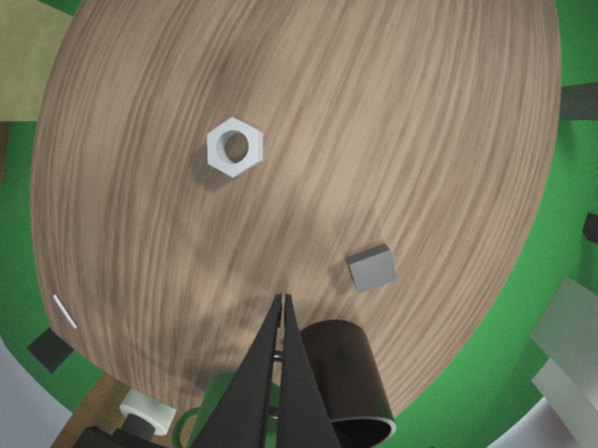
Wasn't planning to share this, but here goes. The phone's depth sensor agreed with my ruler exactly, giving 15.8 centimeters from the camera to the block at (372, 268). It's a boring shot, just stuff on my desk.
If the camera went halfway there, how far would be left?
That comes to 7.9 centimeters.
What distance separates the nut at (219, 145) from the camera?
14 centimeters from the camera.
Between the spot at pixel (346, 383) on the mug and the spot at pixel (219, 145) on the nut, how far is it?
I get 16.7 centimeters.
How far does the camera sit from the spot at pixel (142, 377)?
The depth is 22 centimeters.
